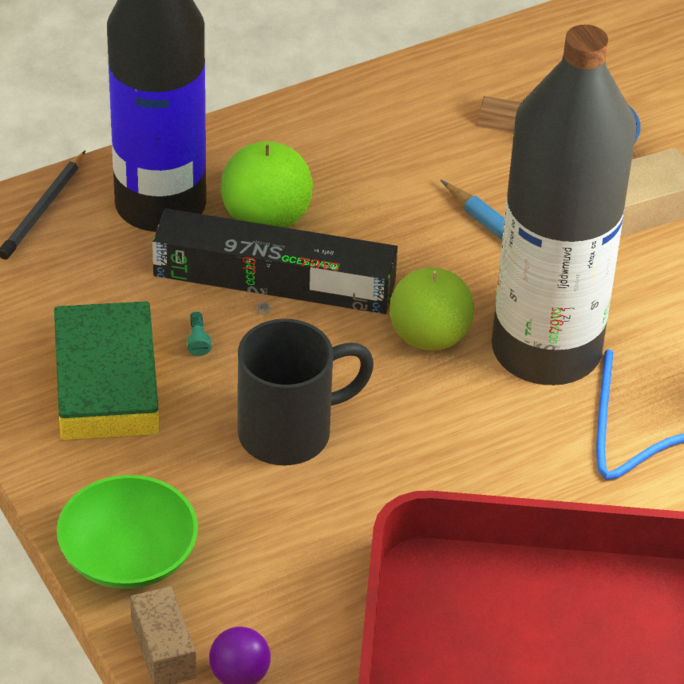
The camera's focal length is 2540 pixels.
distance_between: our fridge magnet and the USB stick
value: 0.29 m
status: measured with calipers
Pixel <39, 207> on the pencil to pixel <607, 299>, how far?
0.48 m
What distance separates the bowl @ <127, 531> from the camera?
Roughly 1.86 m from the viewpoint.
